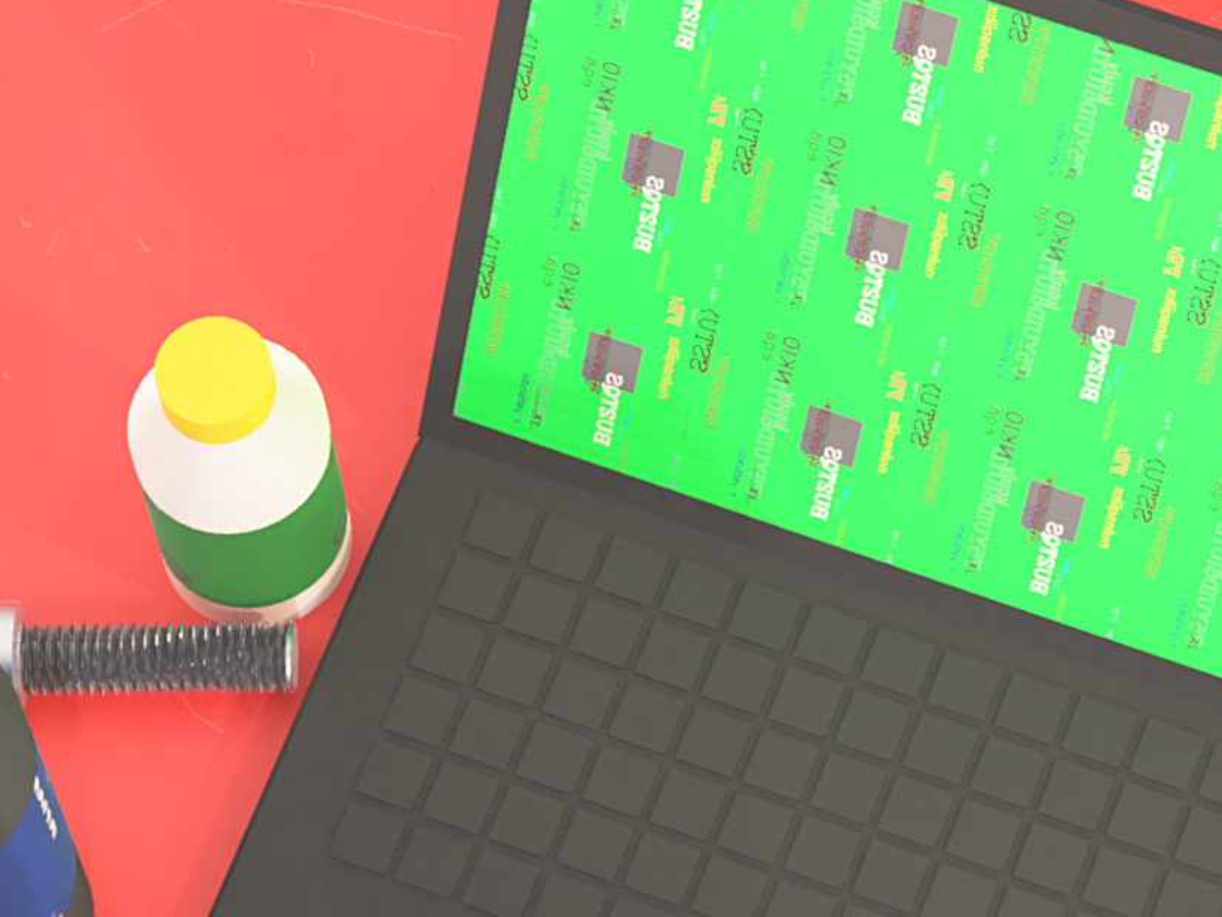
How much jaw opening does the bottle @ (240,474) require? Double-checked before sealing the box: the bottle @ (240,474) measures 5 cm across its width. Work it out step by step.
Real span ≈ 5.0 cm (from the question)
There's nothing to calculate: the width is 5.0 cm.
